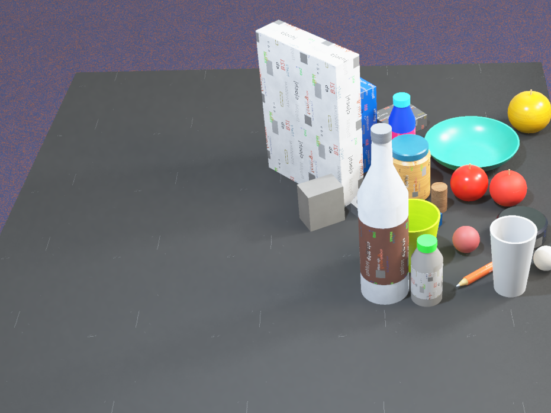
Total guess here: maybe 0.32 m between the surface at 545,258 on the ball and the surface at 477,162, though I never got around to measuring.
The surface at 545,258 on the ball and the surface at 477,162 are 0.33 m apart.
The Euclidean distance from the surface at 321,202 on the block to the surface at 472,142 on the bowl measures 0.37 m.
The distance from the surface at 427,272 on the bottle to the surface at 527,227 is 0.17 m.
